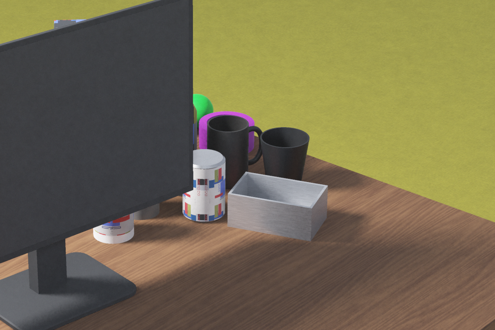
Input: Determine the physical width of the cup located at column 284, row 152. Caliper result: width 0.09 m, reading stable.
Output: 0.09 m.
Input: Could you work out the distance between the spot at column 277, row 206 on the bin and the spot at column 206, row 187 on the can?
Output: About 0.14 m.
